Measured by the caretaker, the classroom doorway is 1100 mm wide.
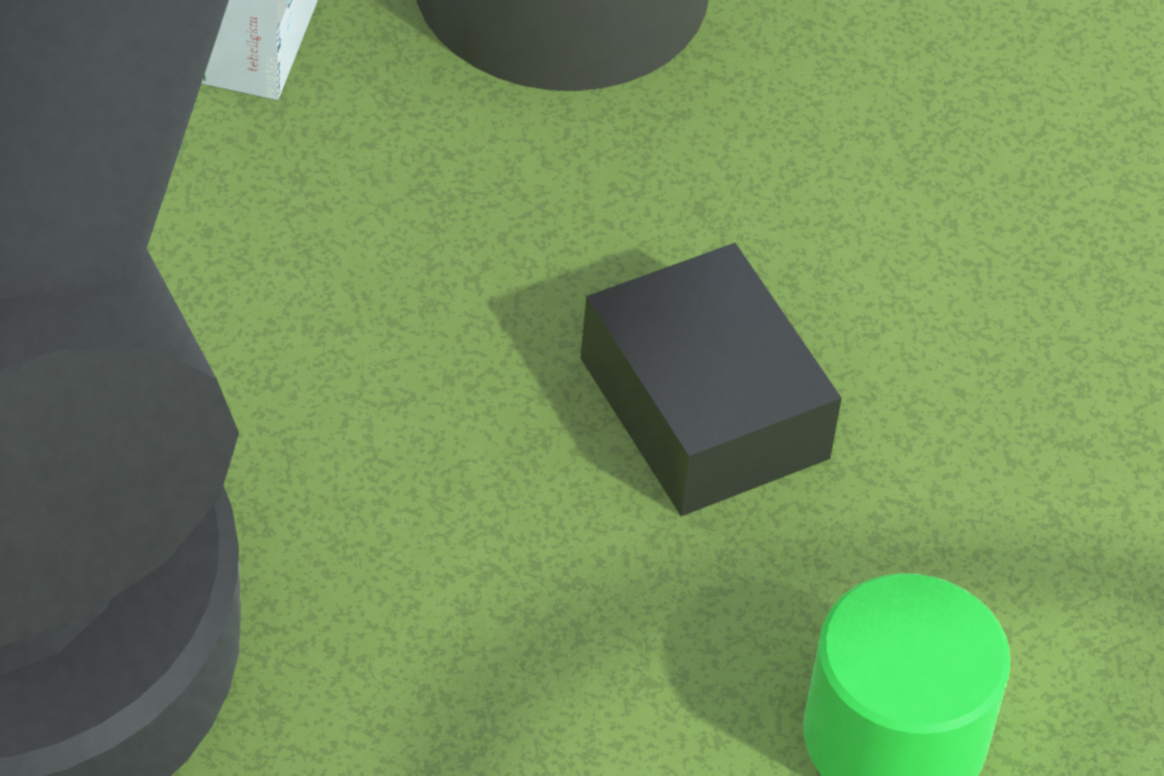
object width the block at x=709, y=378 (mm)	45
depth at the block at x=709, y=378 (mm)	810
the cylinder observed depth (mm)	749
